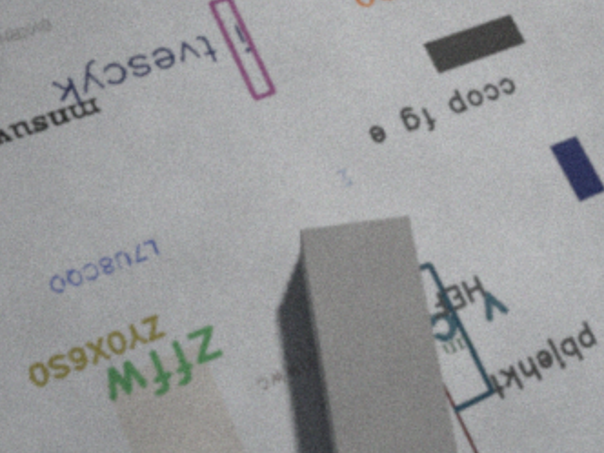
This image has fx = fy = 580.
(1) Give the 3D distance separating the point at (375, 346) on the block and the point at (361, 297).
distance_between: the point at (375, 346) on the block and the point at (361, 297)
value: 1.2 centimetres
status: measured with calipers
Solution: 1.2 centimetres
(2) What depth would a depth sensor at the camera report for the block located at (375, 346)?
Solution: Roughly 13 centimetres
